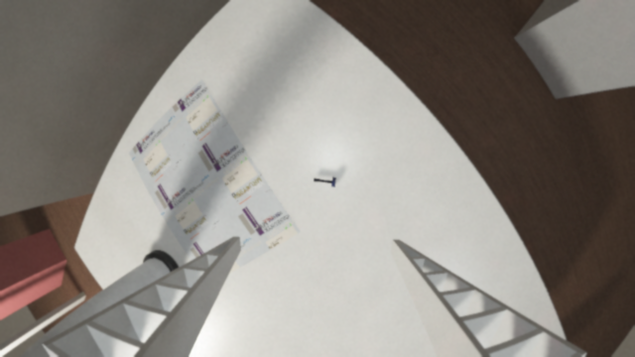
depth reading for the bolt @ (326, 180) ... 36.2 centimetres
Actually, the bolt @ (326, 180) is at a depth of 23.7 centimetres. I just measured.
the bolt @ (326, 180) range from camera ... 23.7 centimetres
